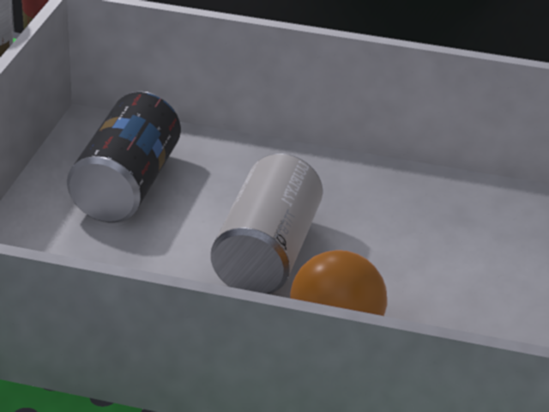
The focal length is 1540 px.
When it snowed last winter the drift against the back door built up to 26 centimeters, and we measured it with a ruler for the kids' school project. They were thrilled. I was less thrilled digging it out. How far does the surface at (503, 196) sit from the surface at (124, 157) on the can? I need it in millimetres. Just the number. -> 342
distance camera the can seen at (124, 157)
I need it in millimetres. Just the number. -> 1302
